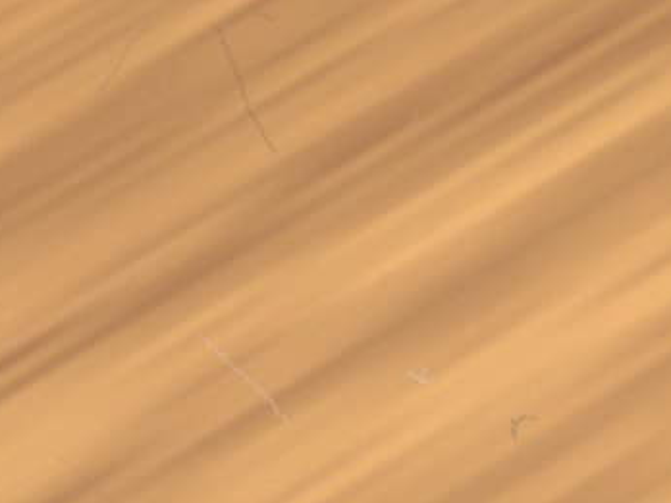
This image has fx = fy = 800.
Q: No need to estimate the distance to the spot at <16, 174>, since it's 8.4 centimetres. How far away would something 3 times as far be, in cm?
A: 25.2 centimetres
